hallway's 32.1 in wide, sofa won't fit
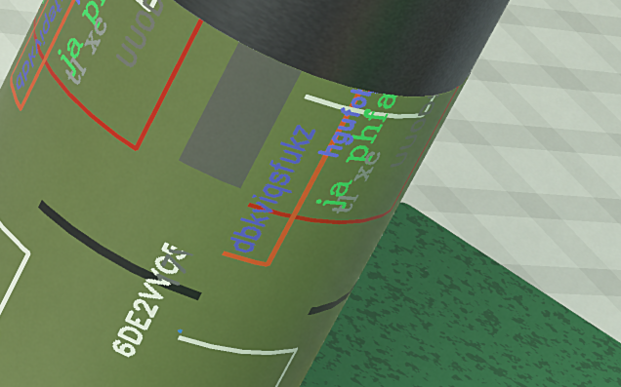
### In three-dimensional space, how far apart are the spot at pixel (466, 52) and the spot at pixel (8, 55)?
10.8 in

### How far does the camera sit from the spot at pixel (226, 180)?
22.7 in

